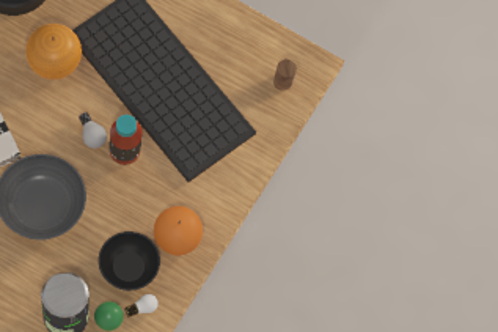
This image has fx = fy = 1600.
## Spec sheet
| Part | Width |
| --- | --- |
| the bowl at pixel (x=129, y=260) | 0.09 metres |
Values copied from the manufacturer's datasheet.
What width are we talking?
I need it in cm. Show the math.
Physical span = 9.0 cm (your figure)
There's nothing to calculate: the width is 9.0 cm.
